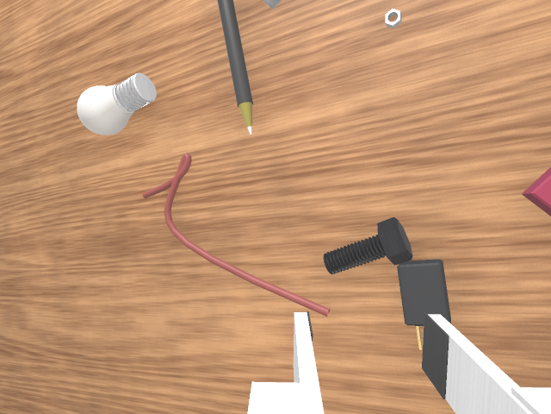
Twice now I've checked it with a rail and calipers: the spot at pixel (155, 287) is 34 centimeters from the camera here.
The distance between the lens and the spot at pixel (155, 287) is 34 centimeters.
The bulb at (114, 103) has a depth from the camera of 31.2 centimeters.
